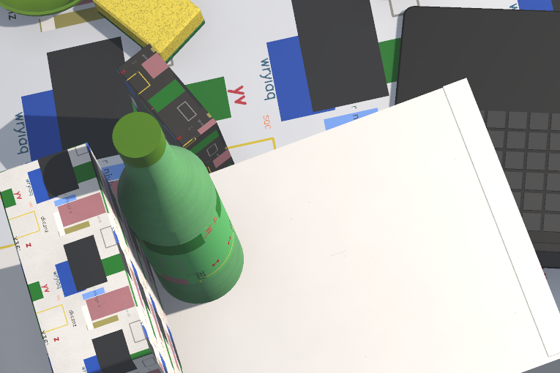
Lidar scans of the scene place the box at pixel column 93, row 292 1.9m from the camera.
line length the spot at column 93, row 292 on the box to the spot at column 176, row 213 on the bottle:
0.09m
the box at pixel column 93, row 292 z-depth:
1.9m
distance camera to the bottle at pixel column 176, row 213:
1.96m
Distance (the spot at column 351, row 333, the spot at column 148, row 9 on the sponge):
0.84m
